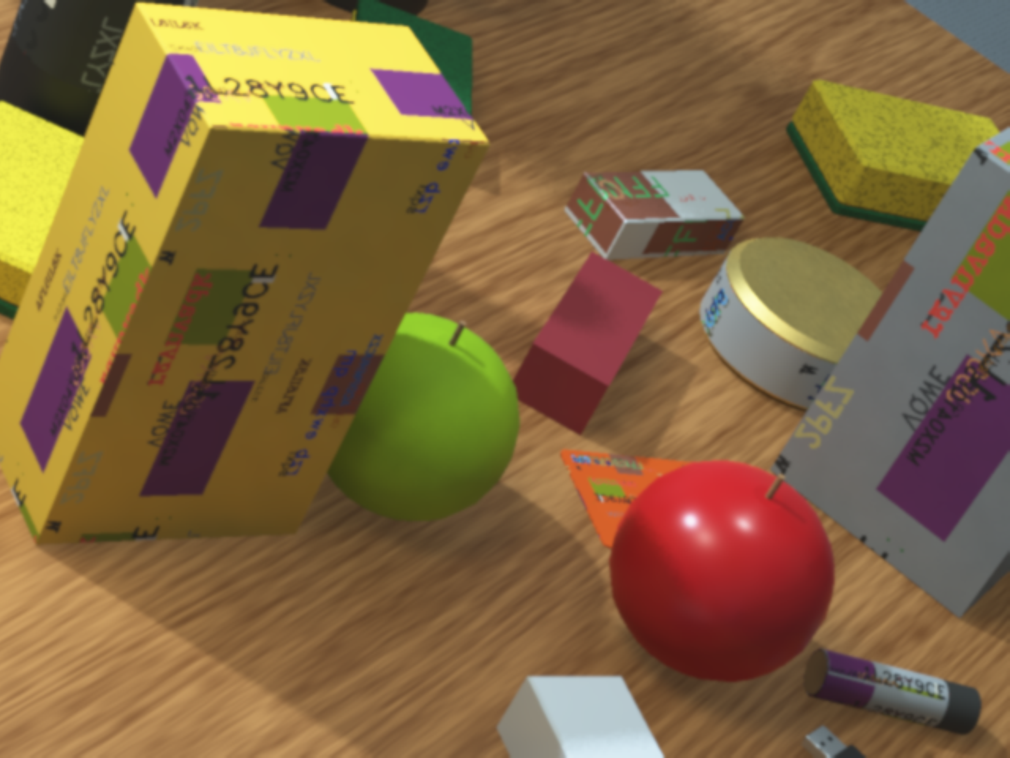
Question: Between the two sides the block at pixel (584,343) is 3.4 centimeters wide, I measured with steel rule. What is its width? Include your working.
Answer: Real size = 3.4 cm (your figure)
Answer: 3.4 cm
